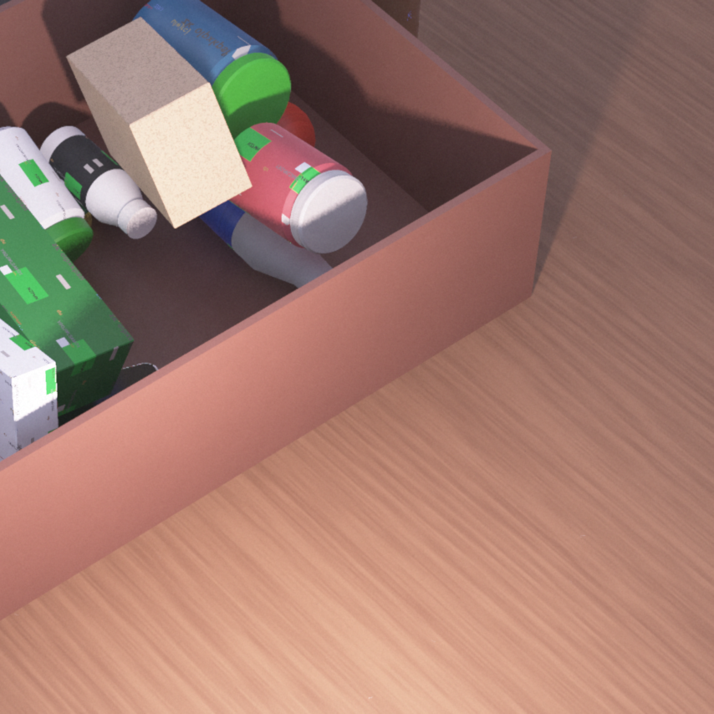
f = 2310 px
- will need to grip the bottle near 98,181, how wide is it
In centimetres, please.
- 4 centimetres.
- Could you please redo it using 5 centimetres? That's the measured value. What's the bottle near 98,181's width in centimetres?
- 5 centimetres.
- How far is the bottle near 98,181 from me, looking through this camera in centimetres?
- 215 centimetres.
